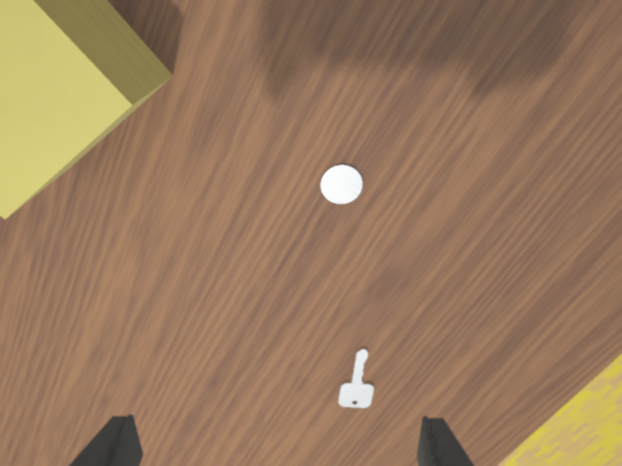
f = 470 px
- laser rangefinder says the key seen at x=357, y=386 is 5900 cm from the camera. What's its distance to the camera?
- That 5900 cm doesn't fit this picture. I'd estimate 31.9 cm.
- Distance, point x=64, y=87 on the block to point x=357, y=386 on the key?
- Around 24.7 cm, point to point.
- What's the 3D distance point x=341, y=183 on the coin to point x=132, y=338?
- 16.9 cm or so.
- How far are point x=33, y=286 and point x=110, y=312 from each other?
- They're about 4.6 cm apart.
